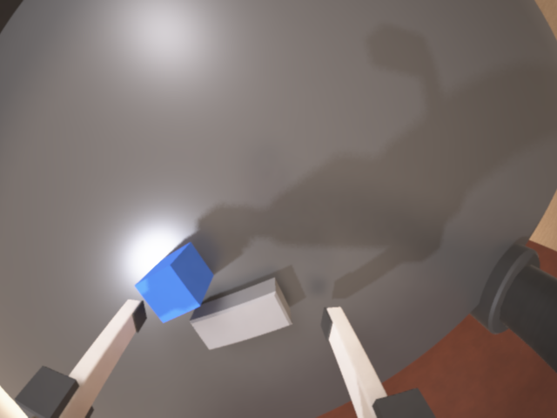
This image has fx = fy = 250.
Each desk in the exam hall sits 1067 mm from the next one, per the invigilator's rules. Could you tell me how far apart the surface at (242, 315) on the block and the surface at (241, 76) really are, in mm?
Approx. 139 mm
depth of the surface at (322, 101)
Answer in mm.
Approx. 134 mm
